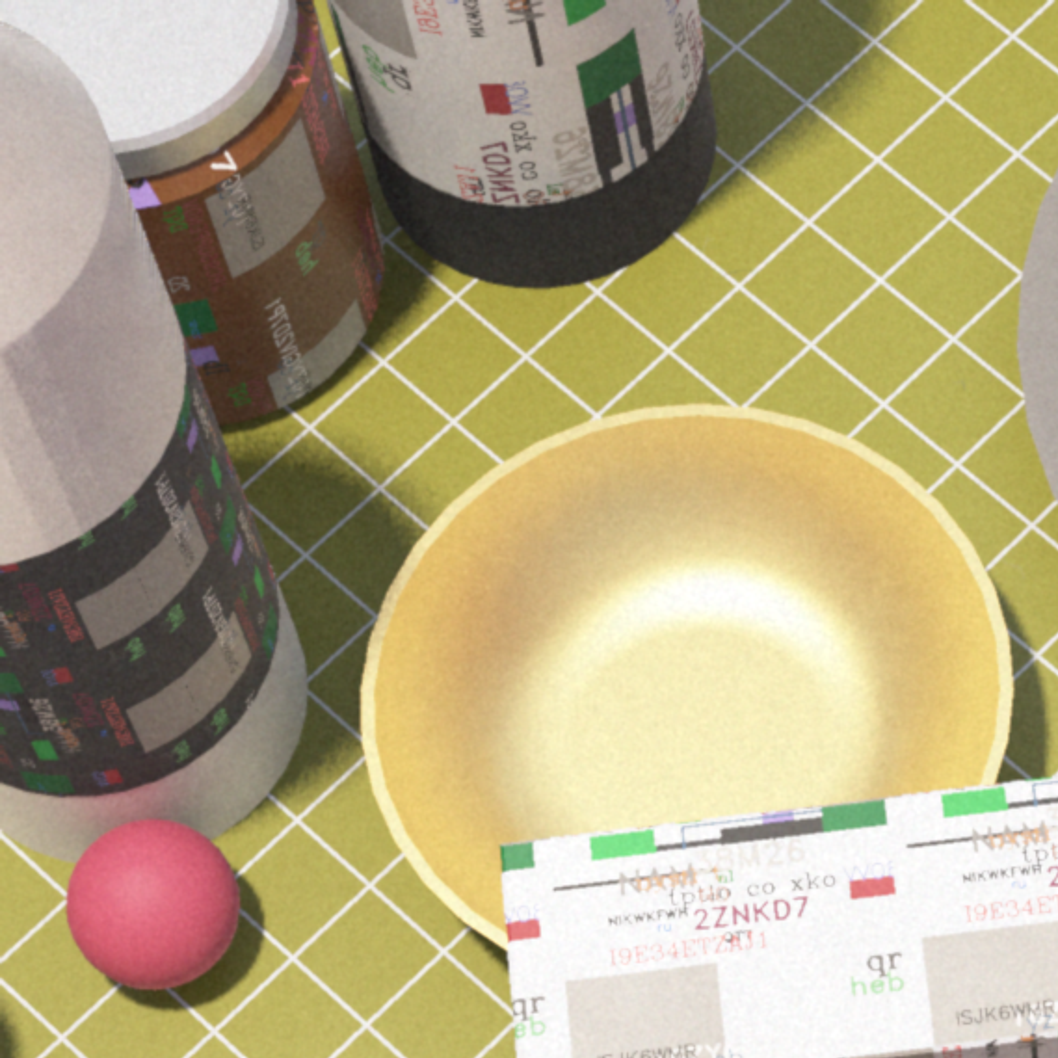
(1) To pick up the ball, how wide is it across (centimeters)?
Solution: 3.9 centimetres
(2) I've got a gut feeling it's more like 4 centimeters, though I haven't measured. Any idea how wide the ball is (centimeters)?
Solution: 3.9 centimetres
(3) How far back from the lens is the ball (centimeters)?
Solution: 106.1 centimetres
